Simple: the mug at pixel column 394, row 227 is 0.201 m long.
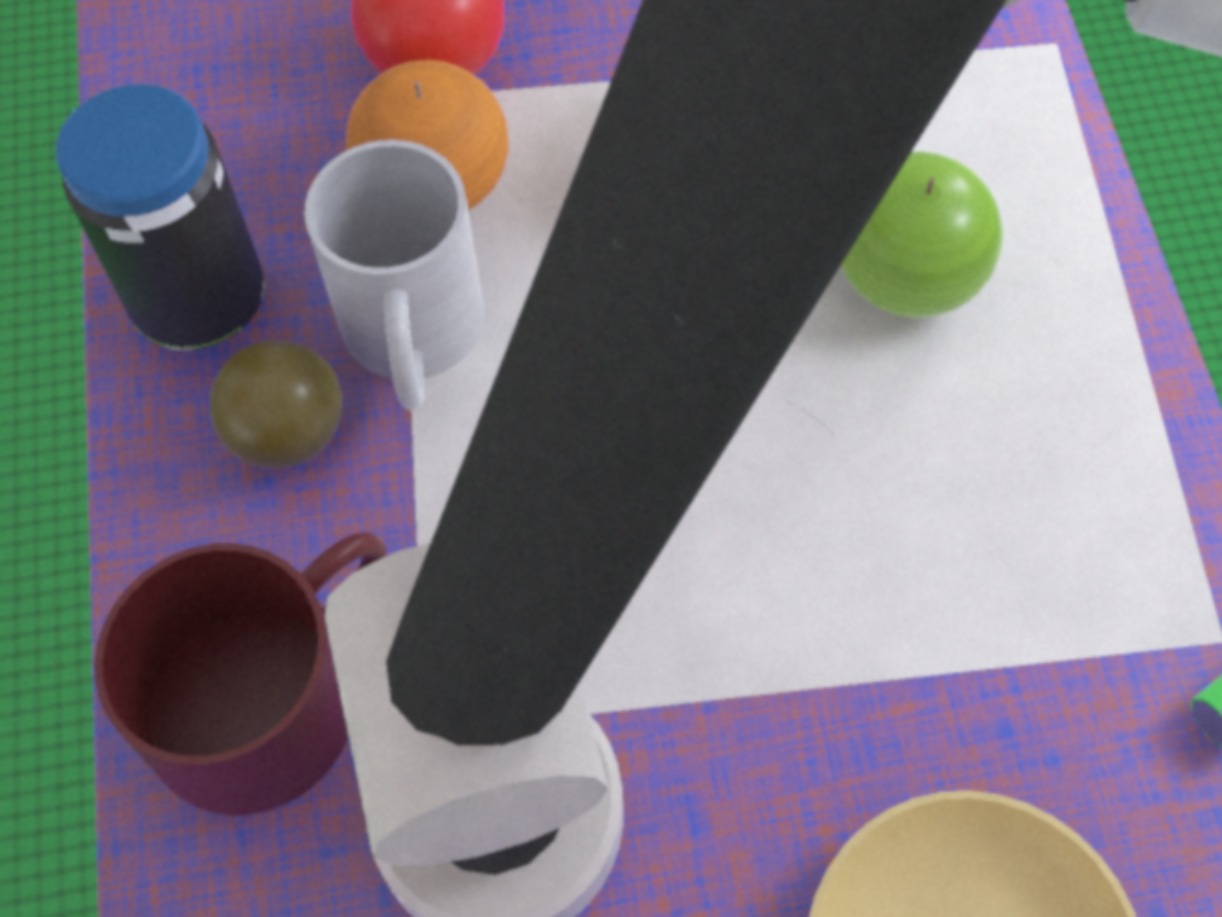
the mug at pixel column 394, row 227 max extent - 0.201 m
